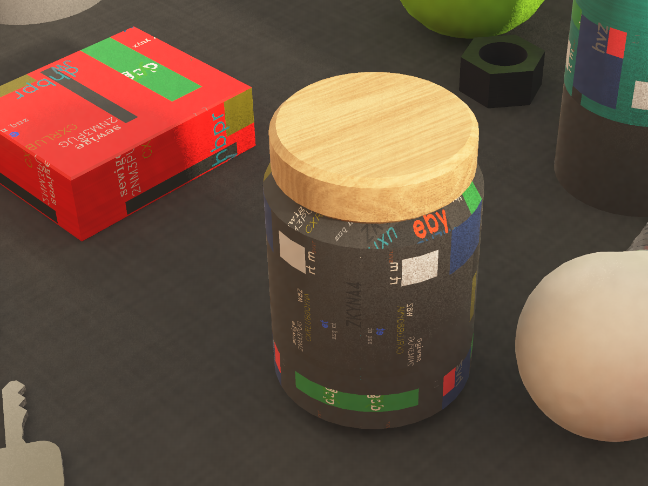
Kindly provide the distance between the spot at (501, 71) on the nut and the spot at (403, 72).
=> 5.3 cm
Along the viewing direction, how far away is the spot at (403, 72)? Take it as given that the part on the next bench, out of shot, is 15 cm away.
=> 54.6 cm
